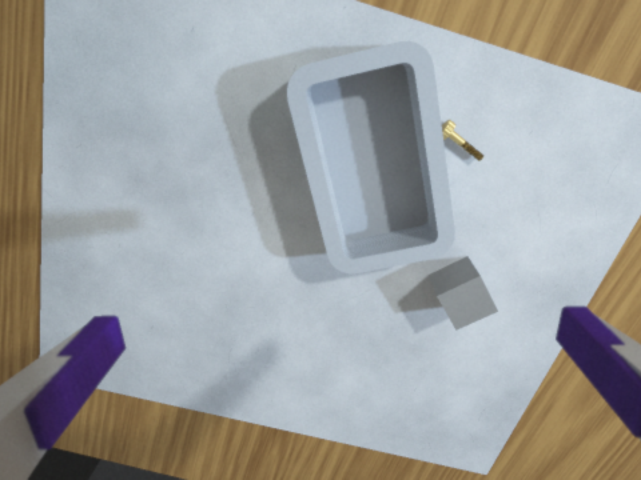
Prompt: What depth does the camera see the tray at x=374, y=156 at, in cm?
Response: Roughly 20.8 centimetres

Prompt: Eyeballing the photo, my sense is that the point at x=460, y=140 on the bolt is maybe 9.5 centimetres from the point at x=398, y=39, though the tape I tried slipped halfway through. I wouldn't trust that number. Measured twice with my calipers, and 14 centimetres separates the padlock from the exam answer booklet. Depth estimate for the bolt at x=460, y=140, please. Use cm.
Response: Roughly 19.9 centimetres

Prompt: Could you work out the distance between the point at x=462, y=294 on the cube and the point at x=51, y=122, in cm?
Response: Roughly 22.2 centimetres

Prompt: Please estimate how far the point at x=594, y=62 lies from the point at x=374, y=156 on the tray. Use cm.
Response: Roughly 11.1 centimetres

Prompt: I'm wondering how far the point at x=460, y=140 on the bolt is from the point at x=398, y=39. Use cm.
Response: Roughly 5.5 centimetres

